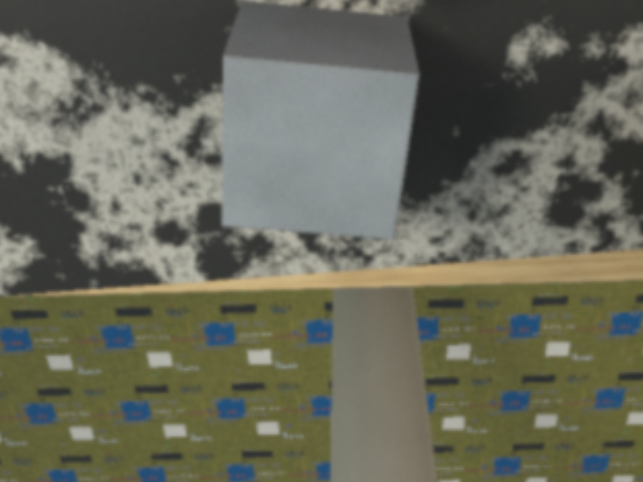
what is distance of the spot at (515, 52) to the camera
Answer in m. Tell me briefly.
The distance from the camera to the spot at (515, 52) is 0.271 metres.
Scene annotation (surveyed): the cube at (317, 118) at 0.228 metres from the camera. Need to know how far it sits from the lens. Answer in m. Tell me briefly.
The distance between the lens and the cube at (317, 118) is 0.228 metres.
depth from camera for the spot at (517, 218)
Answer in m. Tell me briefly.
The spot at (517, 218) is at a depth of 0.304 metres.
